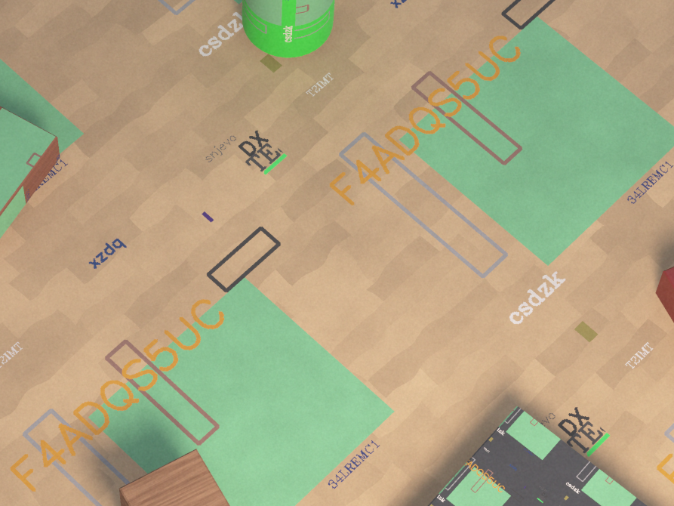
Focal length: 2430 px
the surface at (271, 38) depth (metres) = 1.64
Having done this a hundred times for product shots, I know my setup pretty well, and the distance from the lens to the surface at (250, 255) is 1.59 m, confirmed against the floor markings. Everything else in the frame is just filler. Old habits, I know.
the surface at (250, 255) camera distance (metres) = 1.59
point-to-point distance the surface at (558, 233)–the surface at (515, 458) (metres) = 0.18
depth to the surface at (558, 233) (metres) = 1.61
